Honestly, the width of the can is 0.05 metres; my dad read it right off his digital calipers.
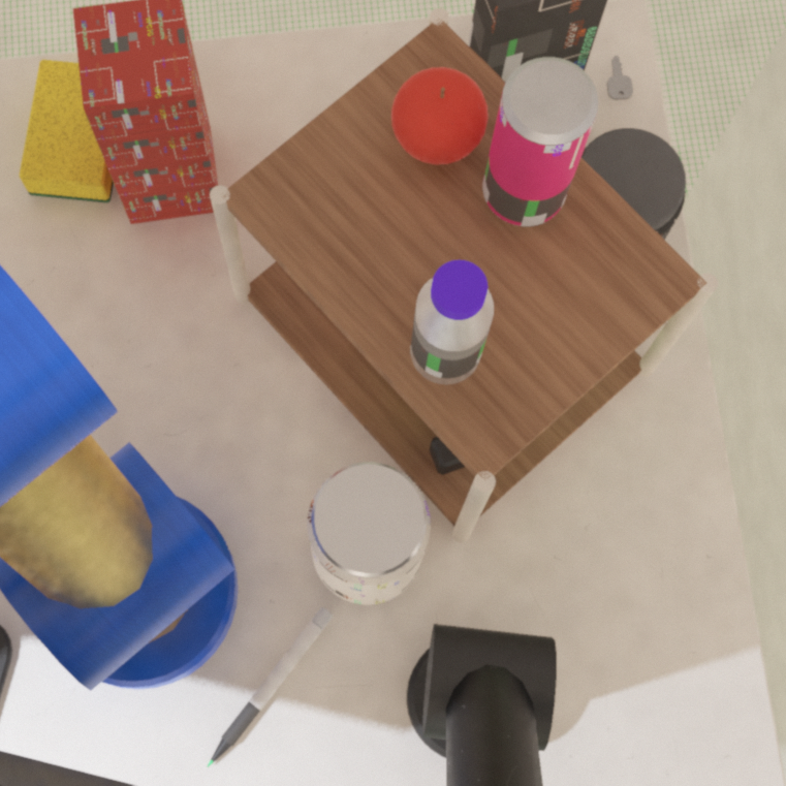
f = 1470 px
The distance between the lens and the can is 0.78 metres.
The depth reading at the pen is 1.01 metres.
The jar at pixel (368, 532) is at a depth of 0.91 metres.
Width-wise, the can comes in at 0.05 metres.
